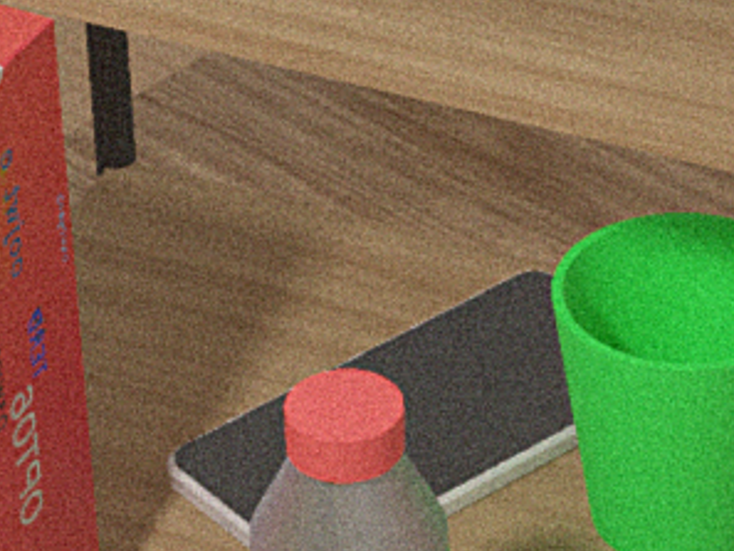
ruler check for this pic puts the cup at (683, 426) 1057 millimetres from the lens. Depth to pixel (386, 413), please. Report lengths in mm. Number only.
966
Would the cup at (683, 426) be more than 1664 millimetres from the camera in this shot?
No
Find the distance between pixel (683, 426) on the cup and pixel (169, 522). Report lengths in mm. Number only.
145
